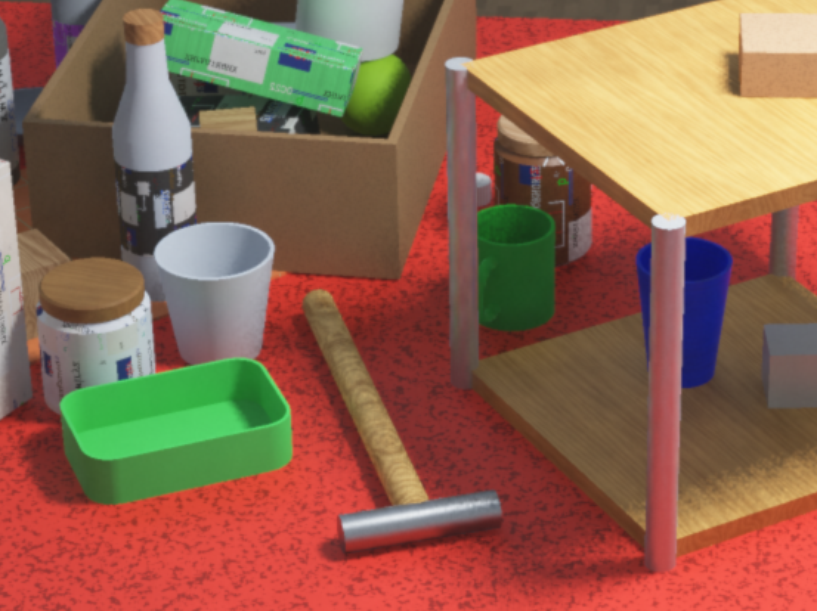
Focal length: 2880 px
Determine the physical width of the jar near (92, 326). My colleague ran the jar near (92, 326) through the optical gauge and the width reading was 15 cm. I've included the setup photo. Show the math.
Physical size ≈ 15.0 cm, as given
So the width is 15.0 cm.
